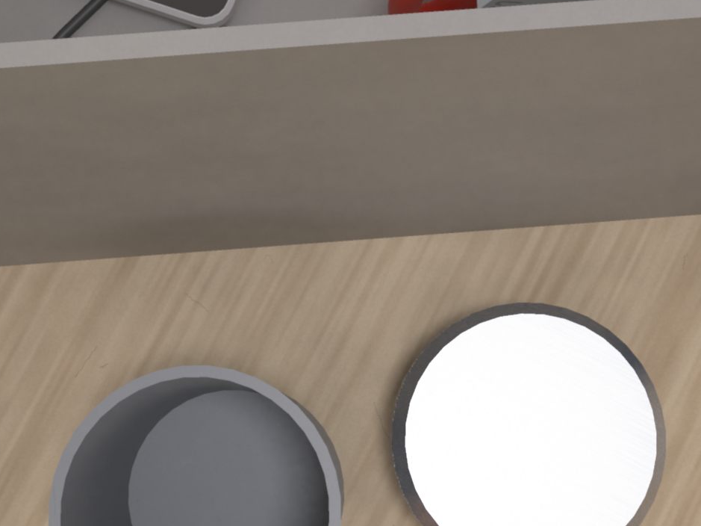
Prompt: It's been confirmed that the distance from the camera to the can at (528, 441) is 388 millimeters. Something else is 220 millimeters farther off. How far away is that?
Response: That would be 608 millimeters.

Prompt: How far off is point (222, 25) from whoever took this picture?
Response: The camera is 433 millimeters from point (222, 25).

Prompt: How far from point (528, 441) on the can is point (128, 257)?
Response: Straight line: 149 millimeters.

